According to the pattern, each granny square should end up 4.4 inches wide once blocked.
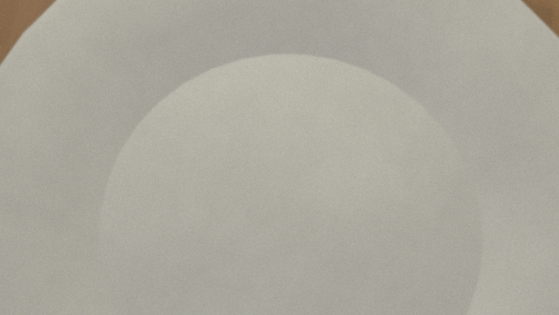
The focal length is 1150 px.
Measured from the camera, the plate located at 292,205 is 15.4 inches away.
